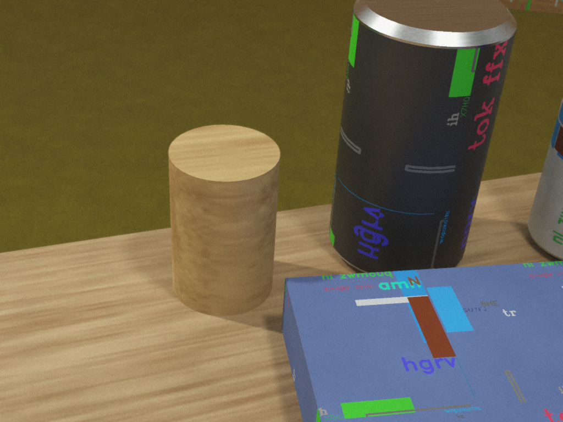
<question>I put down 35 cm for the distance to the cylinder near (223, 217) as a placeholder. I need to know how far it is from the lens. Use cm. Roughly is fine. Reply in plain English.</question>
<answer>About 31 cm.</answer>
